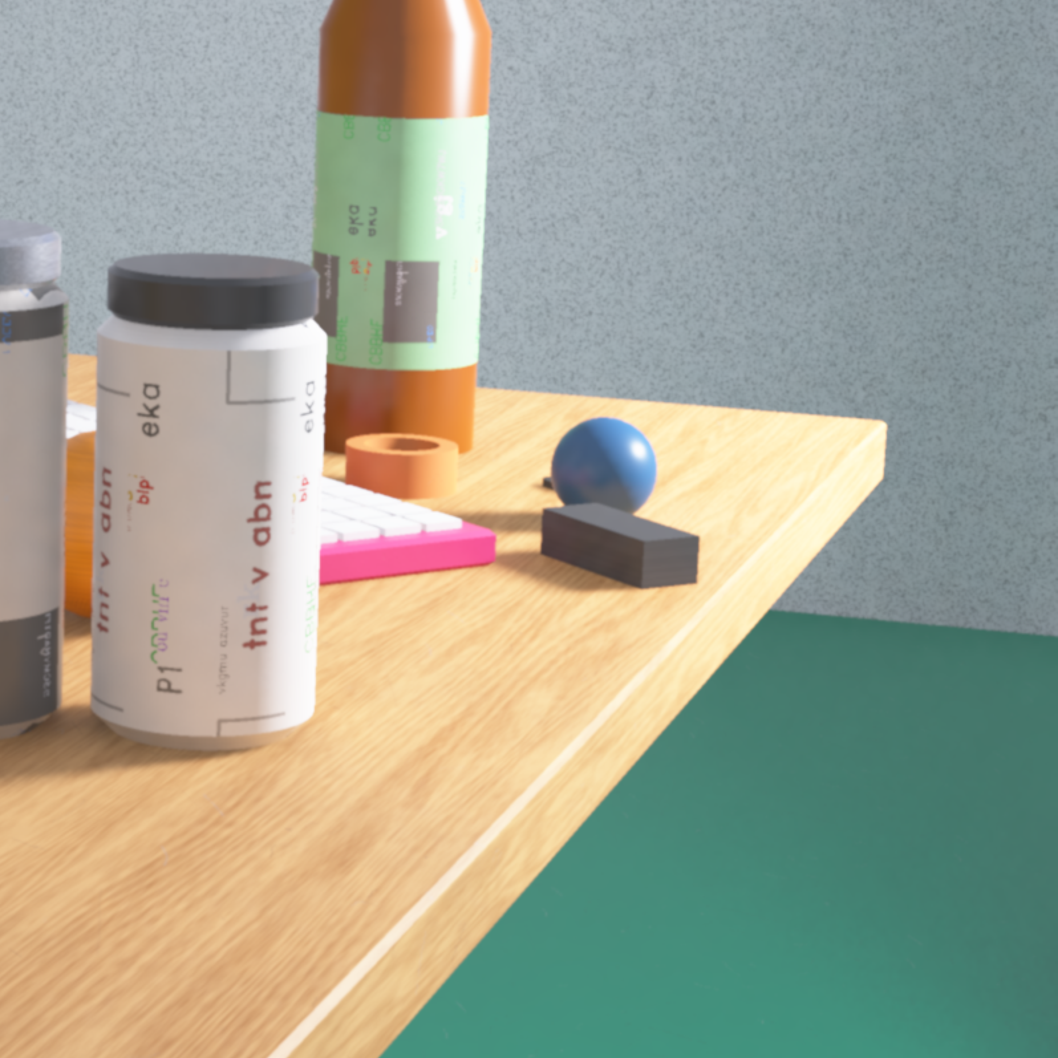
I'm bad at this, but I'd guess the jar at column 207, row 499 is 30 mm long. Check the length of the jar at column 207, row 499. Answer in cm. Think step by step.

Depth: about 92.2 cm
Opposite edges: (201, 749), (213, 254)
Apparent size = sqrt((213 - 201)^2 + (749 - 254)^2) = 495 px
Focal length: about 3140 px
Physical size = depth * apparent size / focal length = 92.2 * 495 / 3140 = 14.5 cm
